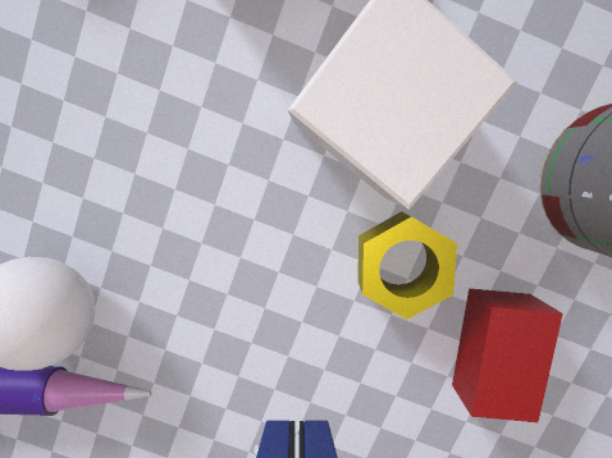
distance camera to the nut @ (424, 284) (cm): 15.6
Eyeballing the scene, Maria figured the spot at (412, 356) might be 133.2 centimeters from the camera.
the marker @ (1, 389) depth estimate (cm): 15.8
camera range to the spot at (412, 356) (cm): 17.1
